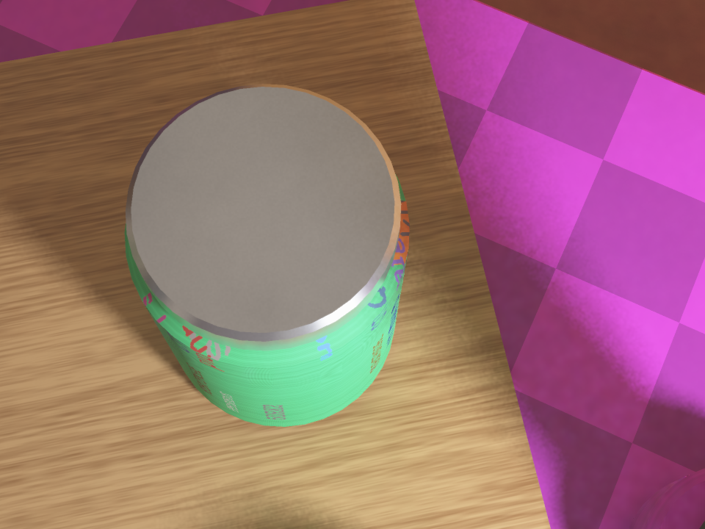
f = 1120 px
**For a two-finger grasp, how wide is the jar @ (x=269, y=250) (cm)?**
8.5

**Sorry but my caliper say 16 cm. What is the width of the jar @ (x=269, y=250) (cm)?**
16

